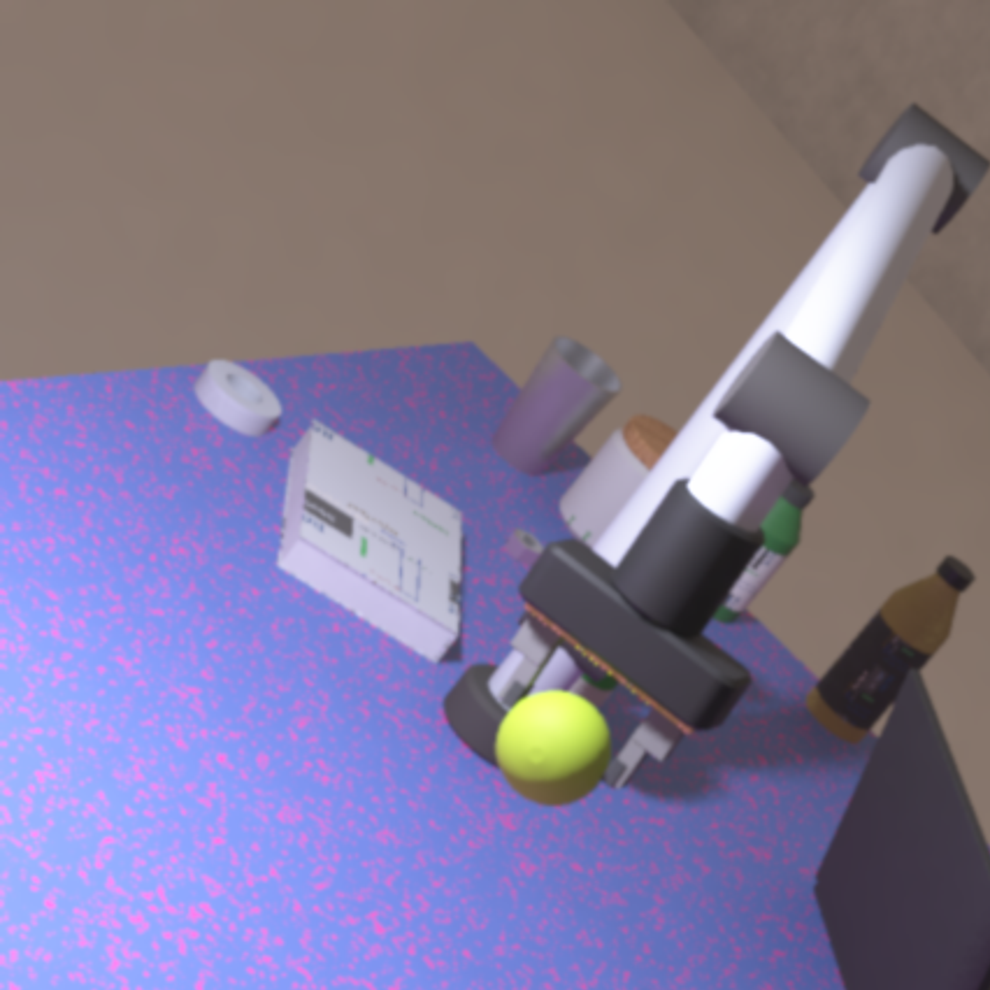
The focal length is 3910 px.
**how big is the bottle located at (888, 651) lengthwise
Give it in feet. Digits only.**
0.6

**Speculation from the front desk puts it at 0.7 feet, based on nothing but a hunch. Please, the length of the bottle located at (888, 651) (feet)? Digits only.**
0.6

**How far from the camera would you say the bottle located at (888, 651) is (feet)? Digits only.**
10.2

